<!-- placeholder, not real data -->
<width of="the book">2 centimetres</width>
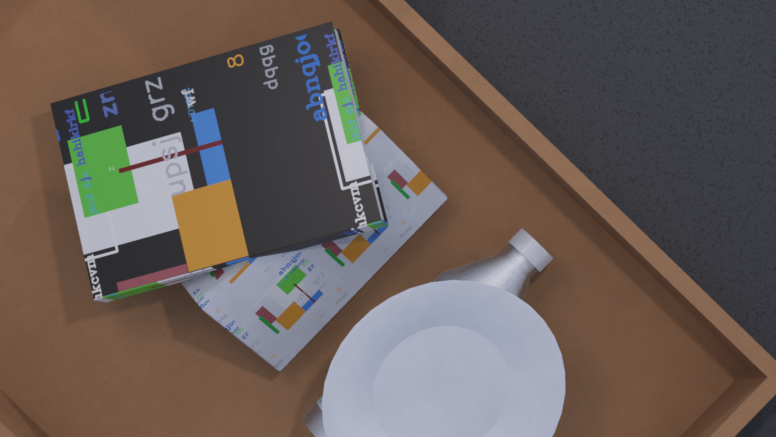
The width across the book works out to 14 centimetres.
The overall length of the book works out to 20 centimetres.
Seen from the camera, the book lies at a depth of 123 centimetres.
